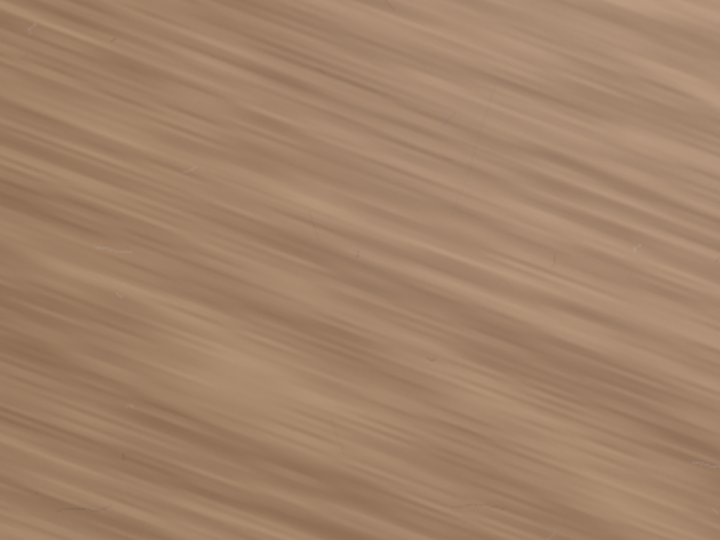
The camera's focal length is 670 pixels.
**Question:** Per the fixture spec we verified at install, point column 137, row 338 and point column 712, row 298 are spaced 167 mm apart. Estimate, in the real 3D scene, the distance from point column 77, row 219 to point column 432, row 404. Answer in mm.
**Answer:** 116 mm

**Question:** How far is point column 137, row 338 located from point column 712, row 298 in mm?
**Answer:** 167 mm

